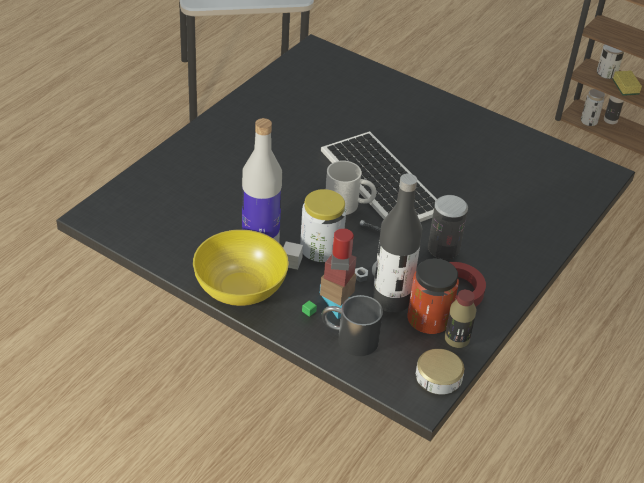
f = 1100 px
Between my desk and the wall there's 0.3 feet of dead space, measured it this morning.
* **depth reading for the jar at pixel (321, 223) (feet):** 7
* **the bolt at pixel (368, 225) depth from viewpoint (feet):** 7.5
